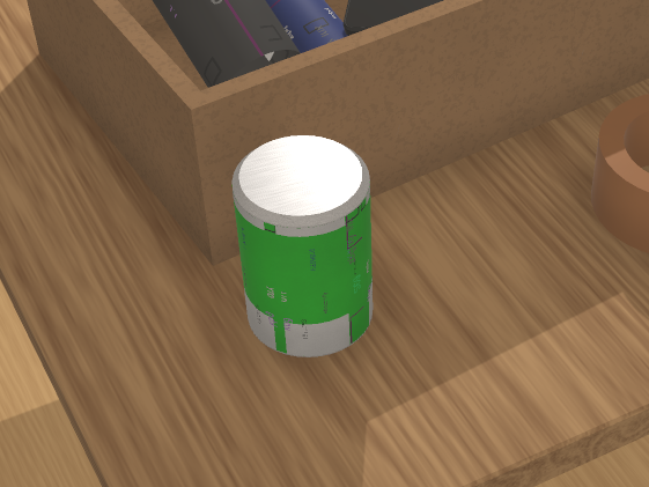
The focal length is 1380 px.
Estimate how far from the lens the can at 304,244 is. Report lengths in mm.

727mm

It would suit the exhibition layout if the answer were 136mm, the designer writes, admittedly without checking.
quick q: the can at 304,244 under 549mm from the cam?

no

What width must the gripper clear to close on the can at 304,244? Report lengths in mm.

71mm

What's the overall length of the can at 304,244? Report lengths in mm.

126mm

